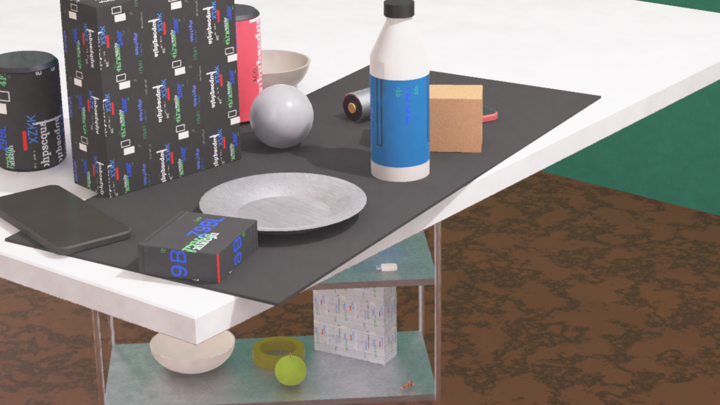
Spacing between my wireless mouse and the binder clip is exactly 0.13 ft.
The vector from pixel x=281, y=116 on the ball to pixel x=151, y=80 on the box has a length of 0.5 ft.
